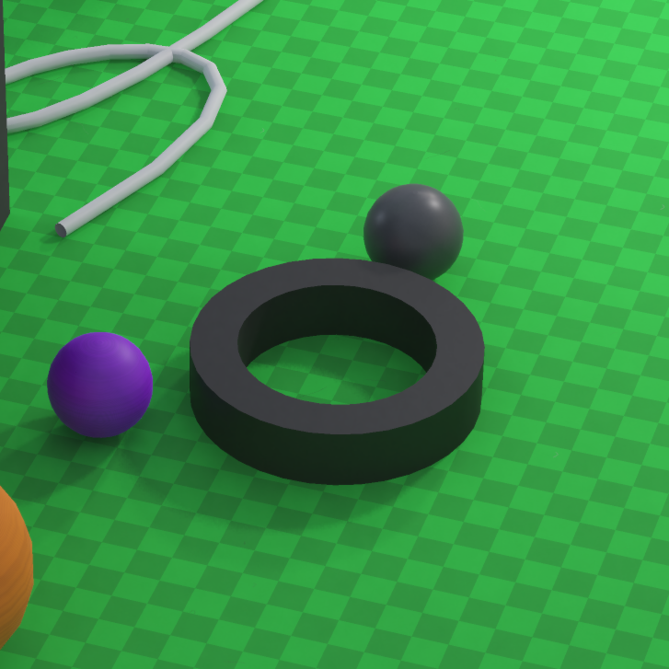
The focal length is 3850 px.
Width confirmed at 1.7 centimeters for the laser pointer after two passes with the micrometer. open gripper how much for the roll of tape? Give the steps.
Distance ~ 144.9 cm
Edges: (190, 371), (482, 371)
Span in pixels = 482 - 190 = 292 px
True span = distance * span in pixels / focal length = 144.9 * 292 / 3850 = 11.0 cm
